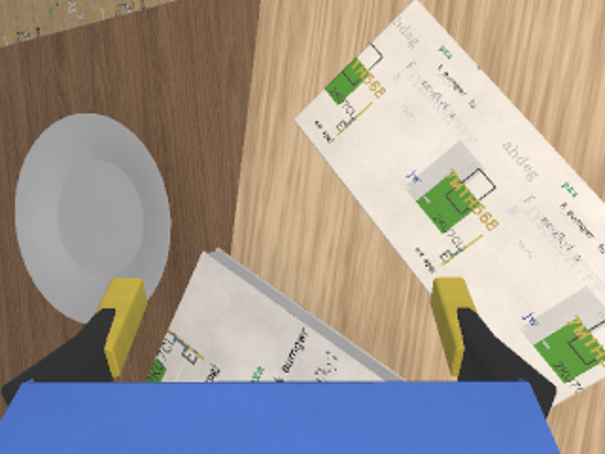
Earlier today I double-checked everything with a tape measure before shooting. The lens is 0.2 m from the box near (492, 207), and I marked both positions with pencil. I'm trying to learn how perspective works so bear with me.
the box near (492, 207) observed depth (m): 0.2
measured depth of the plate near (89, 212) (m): 0.42
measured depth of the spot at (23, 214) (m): 0.44
